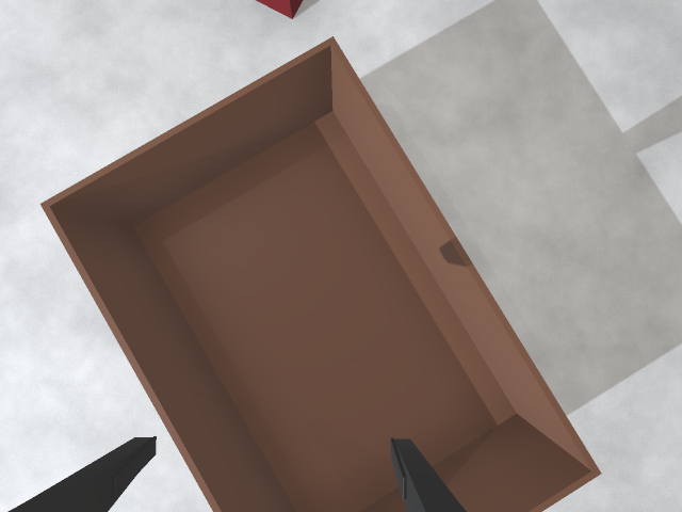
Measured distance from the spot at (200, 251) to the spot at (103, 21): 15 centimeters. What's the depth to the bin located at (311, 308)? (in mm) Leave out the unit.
212
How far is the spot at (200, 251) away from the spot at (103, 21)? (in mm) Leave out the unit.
150
